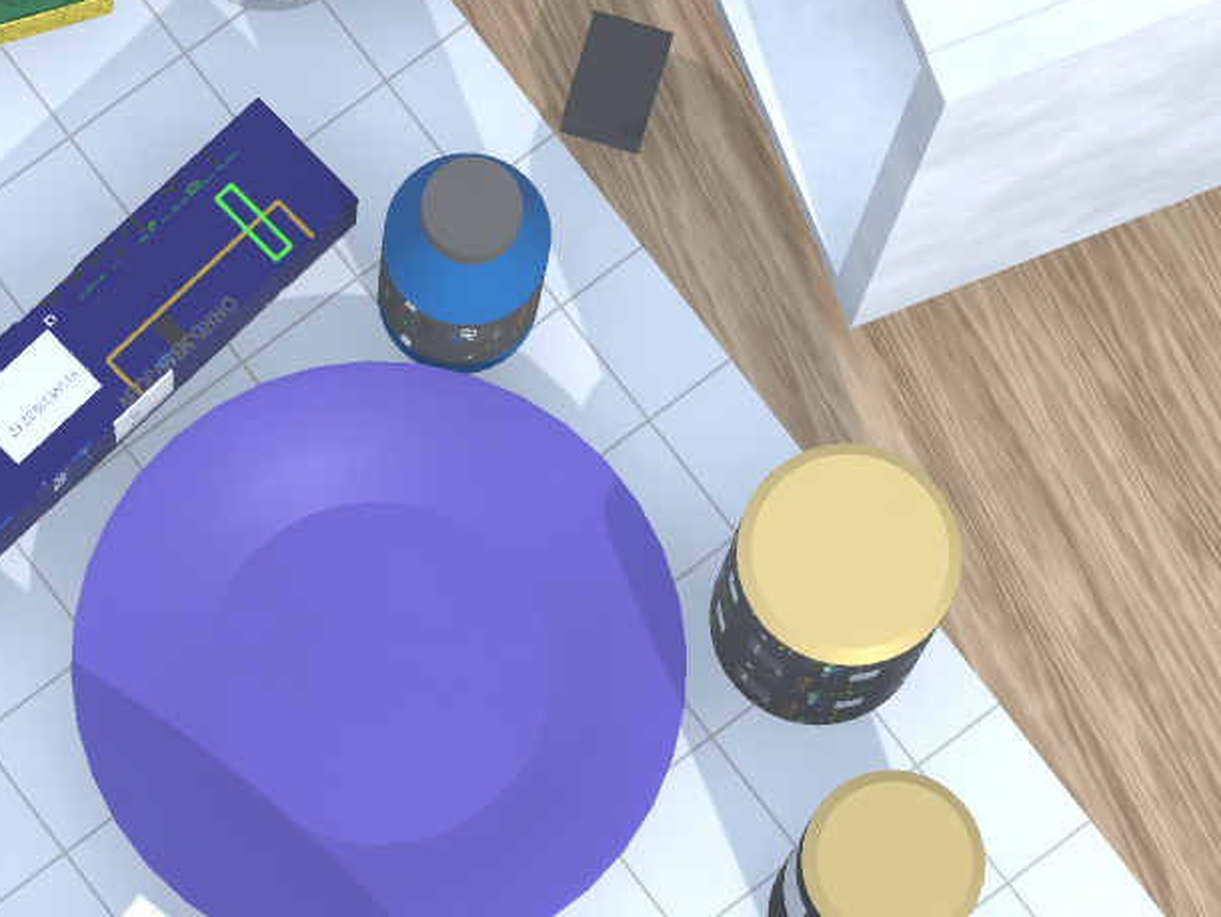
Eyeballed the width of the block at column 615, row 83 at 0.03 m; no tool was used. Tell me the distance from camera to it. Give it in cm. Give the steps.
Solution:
True size ≈ 2.5 cm
Edge pixels: (578, 70), (655, 93)
Size in pixels = √((655 - 578)² + (93 - 70)²) = 80 px
Focal length ≈ 6950 px
Distance = focal length × true size / size in pixels = 6950 × 2.5 / 80 = 217.2 cm
